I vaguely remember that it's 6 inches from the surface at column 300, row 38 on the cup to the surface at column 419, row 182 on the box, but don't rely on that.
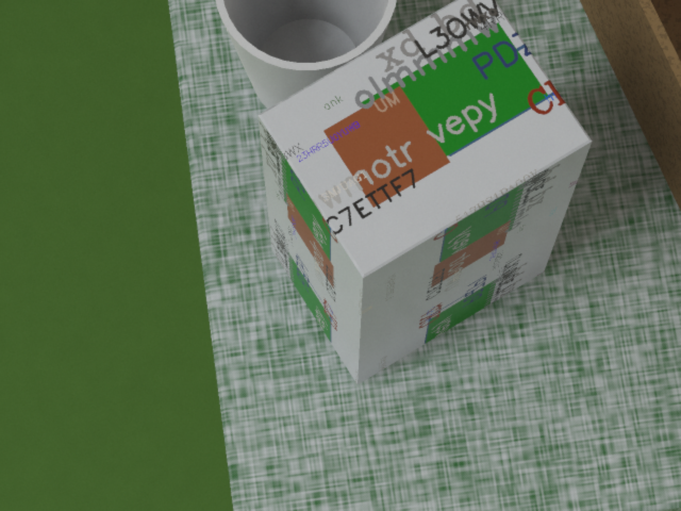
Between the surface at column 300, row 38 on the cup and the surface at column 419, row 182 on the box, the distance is 8 inches.
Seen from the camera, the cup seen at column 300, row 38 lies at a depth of 34 inches.
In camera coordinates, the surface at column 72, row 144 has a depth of 72 inches.
